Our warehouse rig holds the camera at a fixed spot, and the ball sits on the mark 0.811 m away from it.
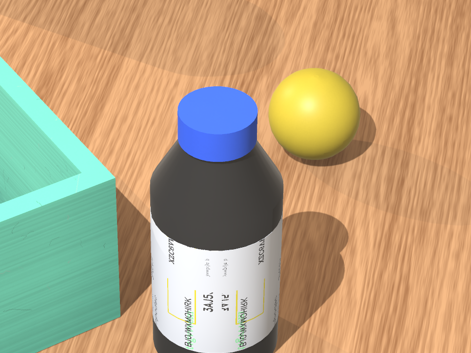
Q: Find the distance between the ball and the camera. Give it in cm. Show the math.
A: Depth = 81.1 cm (as stated)
No estimate is needed, so the answer is 81.1 cm.
